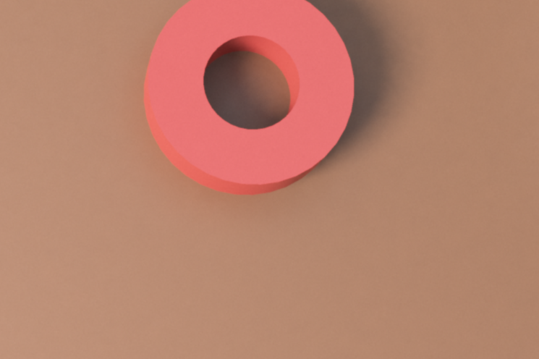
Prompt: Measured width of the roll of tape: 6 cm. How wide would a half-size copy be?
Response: 3 cm

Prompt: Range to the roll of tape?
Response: 45 cm

